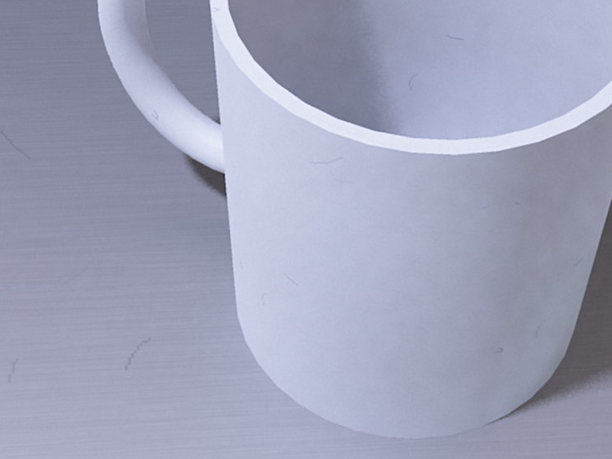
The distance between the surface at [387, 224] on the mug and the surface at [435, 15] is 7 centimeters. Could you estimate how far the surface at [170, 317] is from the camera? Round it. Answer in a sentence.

The camera depth at the surface at [170, 317] is 27 centimeters.

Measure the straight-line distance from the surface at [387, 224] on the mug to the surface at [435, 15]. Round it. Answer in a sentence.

The segment joining the surface at [387, 224] on the mug and the surface at [435, 15] has a length of 7 centimeters.

